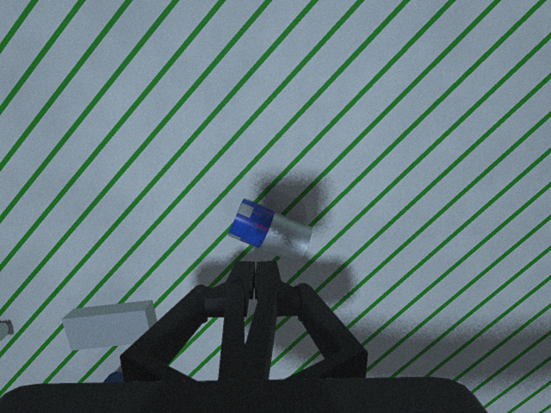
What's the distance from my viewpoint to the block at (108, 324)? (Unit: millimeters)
259mm.
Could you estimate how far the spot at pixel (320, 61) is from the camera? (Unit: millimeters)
230mm, roughly.
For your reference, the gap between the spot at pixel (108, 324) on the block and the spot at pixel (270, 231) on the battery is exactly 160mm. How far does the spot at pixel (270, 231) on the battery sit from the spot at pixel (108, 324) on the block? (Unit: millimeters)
Straight line: 160mm.
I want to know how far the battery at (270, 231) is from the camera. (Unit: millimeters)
The depth is 215mm.
